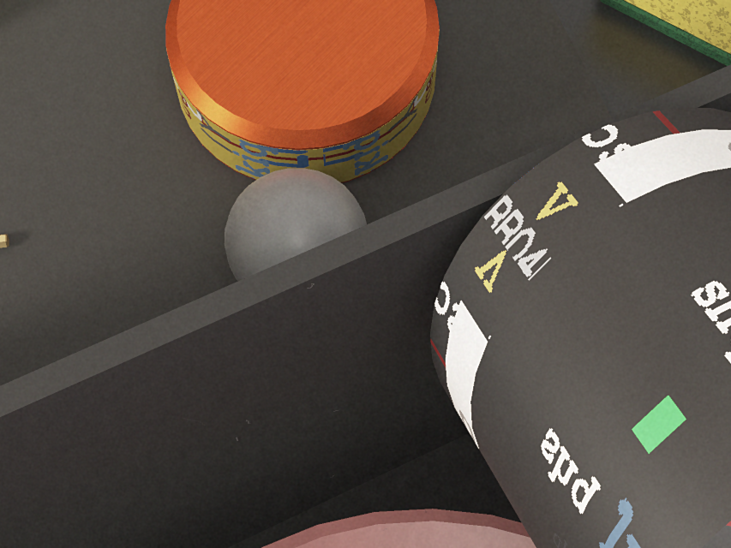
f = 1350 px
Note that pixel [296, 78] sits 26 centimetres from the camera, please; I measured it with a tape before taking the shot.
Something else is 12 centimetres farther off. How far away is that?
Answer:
38 centimetres.
